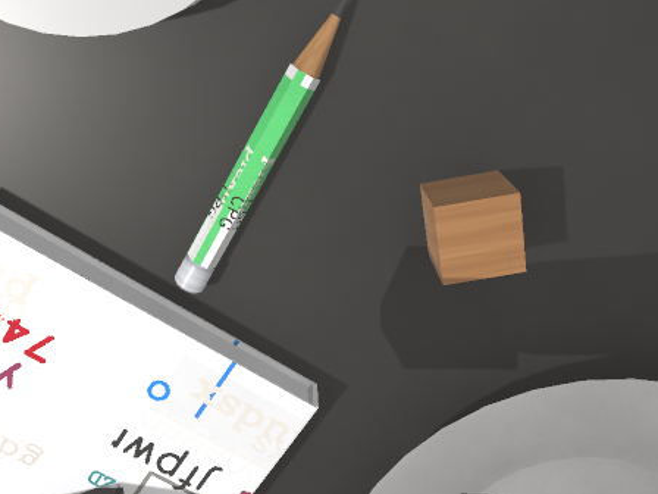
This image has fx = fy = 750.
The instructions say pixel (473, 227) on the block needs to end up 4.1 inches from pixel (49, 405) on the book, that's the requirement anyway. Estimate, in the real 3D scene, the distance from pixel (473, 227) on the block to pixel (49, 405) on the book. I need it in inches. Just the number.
5.6
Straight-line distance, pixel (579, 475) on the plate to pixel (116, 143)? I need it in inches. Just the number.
7.6
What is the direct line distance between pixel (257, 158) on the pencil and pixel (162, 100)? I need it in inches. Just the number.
1.3
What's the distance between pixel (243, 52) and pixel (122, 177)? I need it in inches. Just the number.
2.1
